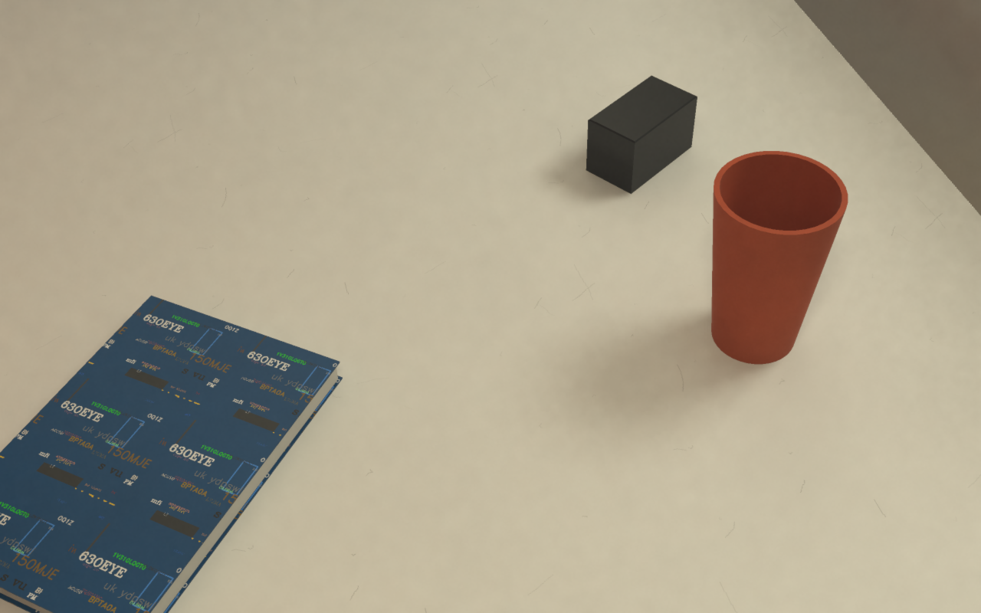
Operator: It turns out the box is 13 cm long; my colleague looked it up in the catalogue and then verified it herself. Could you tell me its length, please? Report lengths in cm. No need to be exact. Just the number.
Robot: 13
